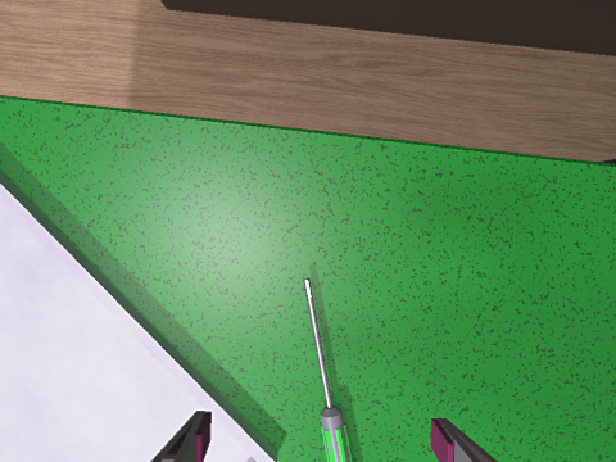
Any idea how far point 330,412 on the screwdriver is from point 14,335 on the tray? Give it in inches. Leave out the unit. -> 7.1
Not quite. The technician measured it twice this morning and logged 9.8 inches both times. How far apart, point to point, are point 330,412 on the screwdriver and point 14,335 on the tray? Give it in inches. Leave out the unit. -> 9.8
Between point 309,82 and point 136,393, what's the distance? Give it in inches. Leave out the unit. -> 46.3
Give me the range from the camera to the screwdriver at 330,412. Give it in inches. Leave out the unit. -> 13.8
